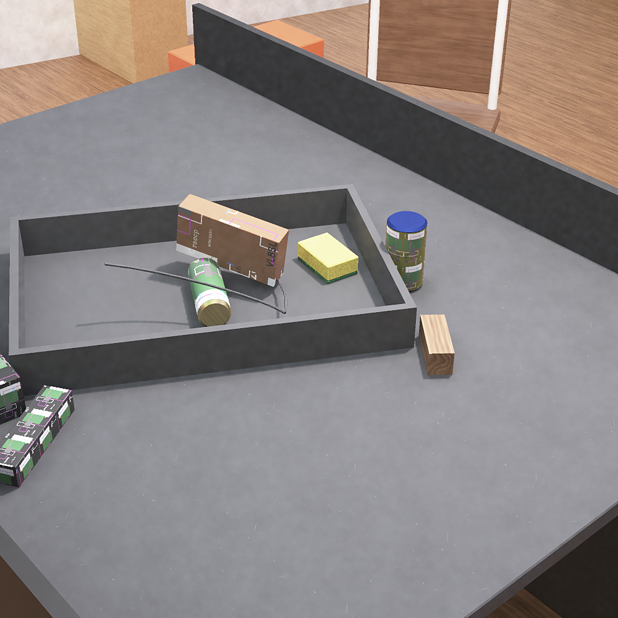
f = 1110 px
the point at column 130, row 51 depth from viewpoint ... 15 feet
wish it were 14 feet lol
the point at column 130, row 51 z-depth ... 15 feet
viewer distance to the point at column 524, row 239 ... 7 feet
